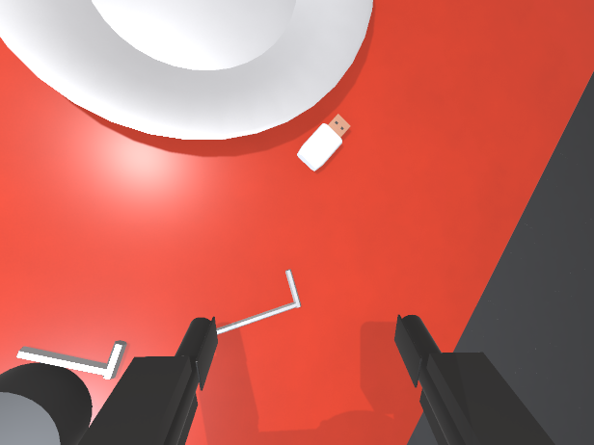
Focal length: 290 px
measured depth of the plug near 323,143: 19.2cm
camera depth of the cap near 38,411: 13.5cm
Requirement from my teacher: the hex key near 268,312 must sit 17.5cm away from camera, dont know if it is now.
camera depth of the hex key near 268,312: 18.6cm
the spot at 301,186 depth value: 19.6cm
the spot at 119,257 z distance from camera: 17.3cm
